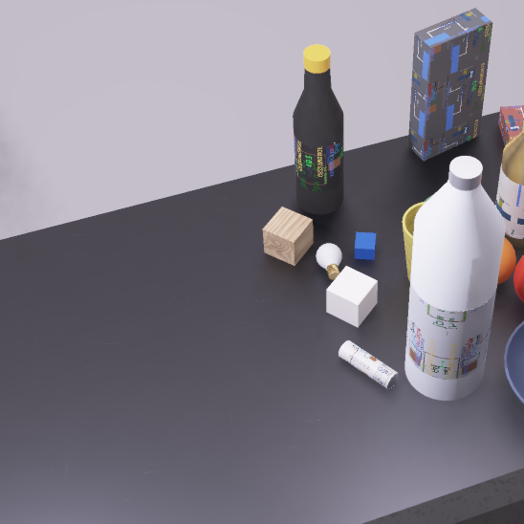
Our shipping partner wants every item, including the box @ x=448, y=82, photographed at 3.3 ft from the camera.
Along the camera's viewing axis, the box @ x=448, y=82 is 4.7 ft out.
